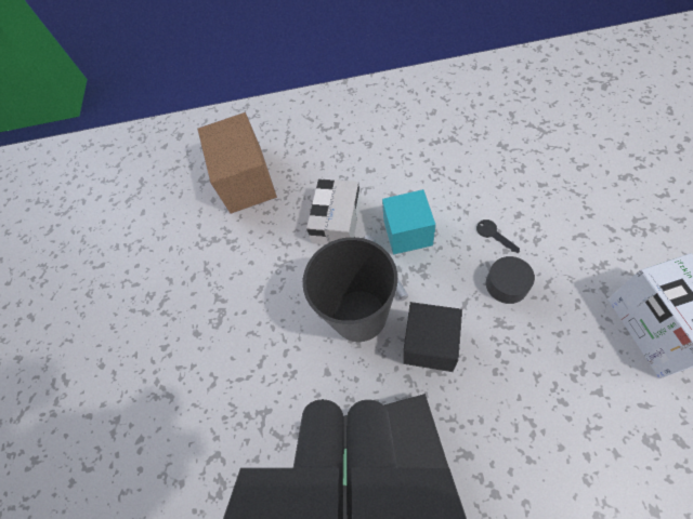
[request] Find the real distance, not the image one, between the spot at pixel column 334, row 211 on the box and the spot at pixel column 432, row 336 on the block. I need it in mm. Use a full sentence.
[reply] In the real scene, the spot at pixel column 334, row 211 on the box and the spot at pixel column 432, row 336 on the block are separated by 173mm, point to point.
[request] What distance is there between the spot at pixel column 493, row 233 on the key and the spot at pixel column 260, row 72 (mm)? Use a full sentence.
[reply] The Euclidean distance from the spot at pixel column 493, row 233 on the key to the spot at pixel column 260, row 72 measures 1651mm.
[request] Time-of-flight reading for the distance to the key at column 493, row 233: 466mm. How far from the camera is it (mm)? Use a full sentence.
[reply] Relative to the camera, the key at column 493, row 233 sits at a depth of 466mm.
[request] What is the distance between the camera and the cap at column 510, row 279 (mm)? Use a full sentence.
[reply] The cap at column 510, row 279 is at a depth of 418mm.
